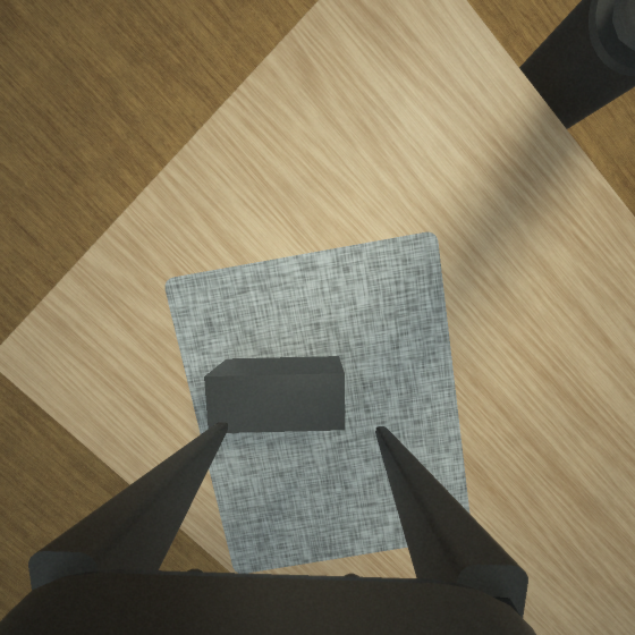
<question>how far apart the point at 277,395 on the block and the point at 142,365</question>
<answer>6 inches</answer>
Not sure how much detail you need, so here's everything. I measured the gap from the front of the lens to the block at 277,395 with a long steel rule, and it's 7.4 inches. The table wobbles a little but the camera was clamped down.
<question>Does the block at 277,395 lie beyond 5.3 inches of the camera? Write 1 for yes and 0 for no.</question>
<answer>1</answer>
